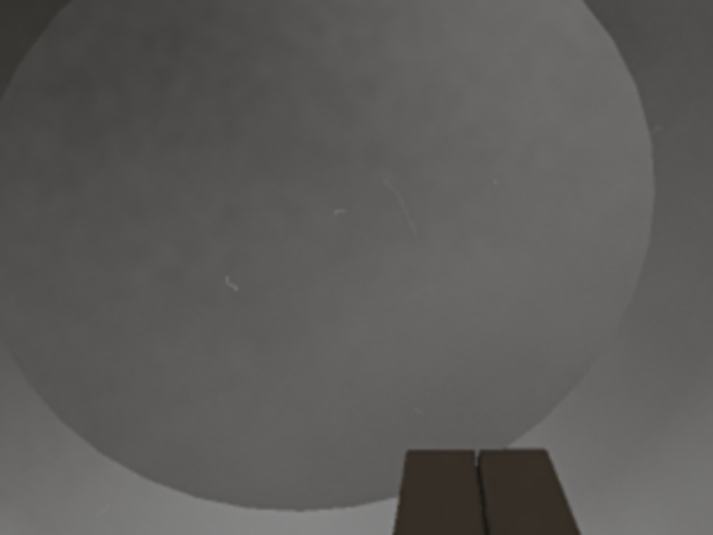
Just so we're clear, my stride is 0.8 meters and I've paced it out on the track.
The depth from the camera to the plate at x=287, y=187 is 0.25 meters.
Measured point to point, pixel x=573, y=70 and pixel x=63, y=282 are 0.09 meters apart.
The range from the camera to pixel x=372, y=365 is 0.26 meters.
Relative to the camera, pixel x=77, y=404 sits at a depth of 0.26 meters.
